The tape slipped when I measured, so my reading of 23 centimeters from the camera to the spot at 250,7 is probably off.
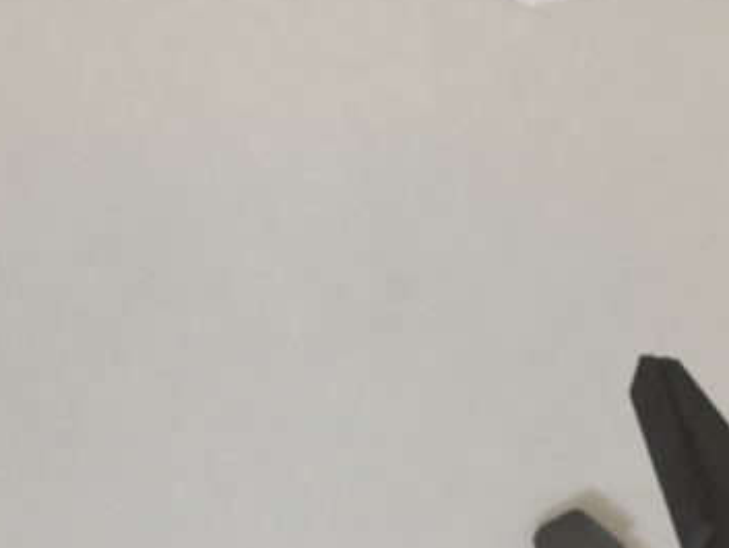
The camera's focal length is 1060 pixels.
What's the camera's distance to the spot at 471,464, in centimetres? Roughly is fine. about 29 centimeters
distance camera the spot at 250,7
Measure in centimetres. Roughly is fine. about 20 centimeters
